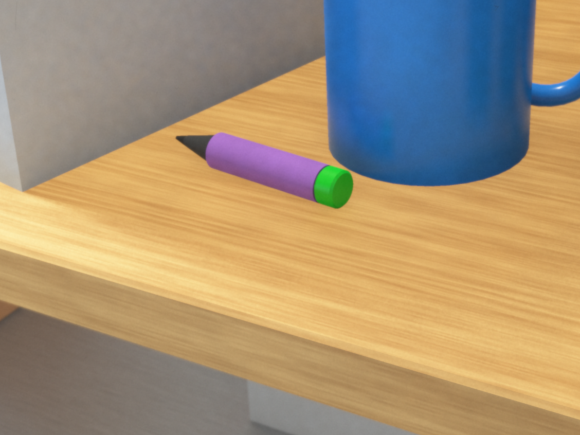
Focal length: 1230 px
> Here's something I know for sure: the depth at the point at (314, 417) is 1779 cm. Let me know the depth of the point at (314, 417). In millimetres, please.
1779 cm can't be right. It looks like about 1779 millimeters.
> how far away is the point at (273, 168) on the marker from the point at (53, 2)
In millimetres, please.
117 millimeters.
